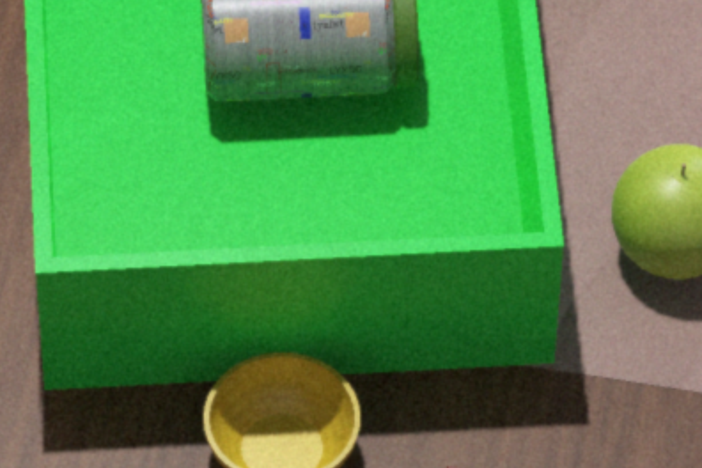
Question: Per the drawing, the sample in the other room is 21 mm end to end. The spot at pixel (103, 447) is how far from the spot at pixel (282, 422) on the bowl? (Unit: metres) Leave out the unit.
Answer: 0.11

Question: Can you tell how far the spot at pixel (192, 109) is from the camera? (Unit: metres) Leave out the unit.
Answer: 2.95

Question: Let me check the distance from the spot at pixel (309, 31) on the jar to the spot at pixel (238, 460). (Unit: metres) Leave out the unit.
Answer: 0.27

